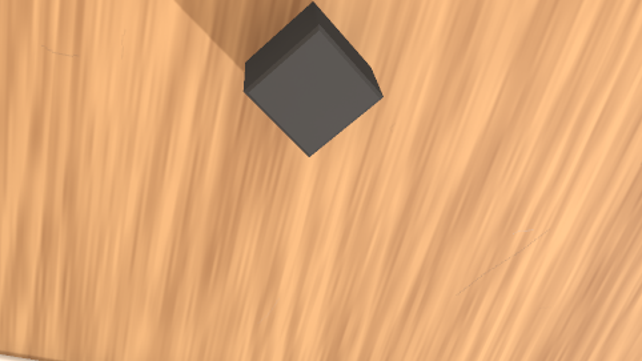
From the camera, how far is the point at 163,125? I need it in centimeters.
33
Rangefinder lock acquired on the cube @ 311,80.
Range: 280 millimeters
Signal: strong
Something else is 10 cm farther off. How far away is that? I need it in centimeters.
38
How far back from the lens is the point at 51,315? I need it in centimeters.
37.6
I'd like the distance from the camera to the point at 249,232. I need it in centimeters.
36
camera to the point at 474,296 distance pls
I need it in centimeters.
39.1
